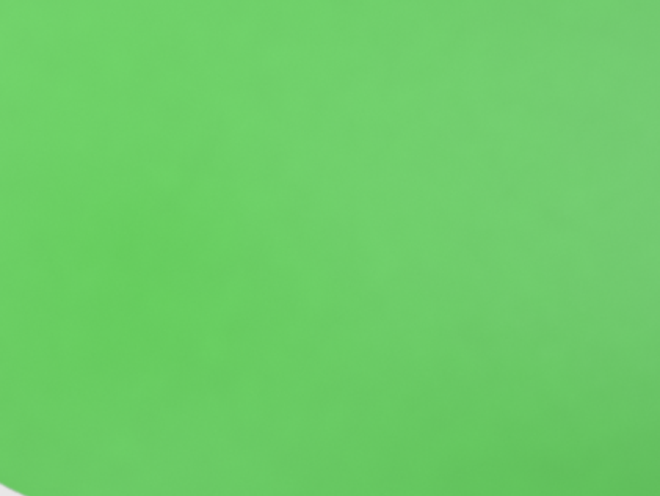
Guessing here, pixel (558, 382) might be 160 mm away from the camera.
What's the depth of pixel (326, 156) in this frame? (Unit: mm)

209 mm

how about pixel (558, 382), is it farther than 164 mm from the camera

yes

